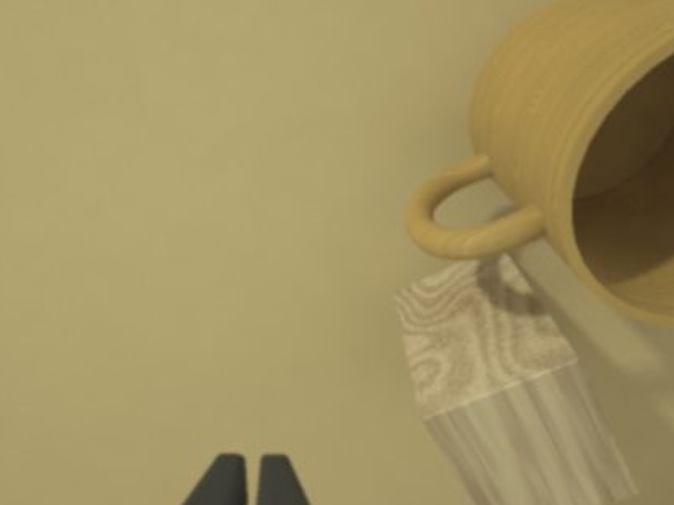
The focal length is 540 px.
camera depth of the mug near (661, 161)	22.4 centimetres
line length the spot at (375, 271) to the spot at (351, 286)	1.4 centimetres
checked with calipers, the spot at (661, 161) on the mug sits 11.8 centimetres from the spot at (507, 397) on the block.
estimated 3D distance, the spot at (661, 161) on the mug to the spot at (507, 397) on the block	11.8 centimetres
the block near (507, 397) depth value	18.2 centimetres
